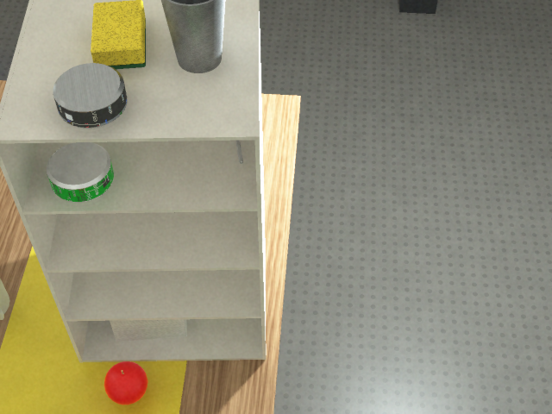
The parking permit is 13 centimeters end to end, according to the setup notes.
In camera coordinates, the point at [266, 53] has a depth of 299 centimeters.
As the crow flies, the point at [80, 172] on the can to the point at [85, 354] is 45 centimeters.
